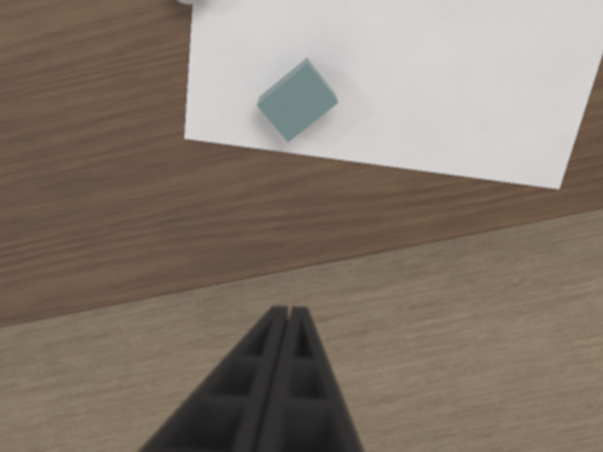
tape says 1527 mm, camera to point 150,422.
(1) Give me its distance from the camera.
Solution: 1527 mm
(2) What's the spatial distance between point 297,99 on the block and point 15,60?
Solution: 195 mm
